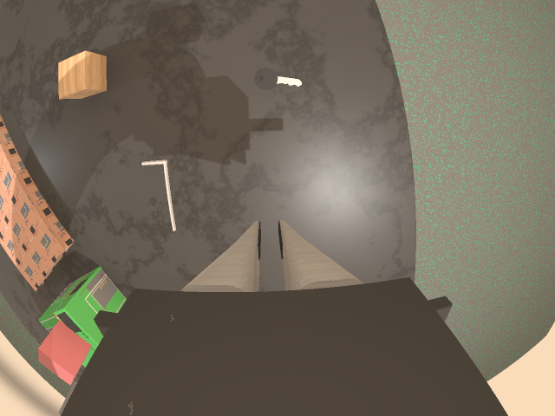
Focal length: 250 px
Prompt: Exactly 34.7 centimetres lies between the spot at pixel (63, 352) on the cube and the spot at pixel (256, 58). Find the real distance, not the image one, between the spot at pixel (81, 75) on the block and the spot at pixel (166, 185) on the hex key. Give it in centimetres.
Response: About 13.4 centimetres

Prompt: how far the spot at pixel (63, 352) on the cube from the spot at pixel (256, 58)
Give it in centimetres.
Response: 34.7 centimetres

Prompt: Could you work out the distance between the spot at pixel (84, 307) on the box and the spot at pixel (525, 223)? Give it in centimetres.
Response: About 240.3 centimetres

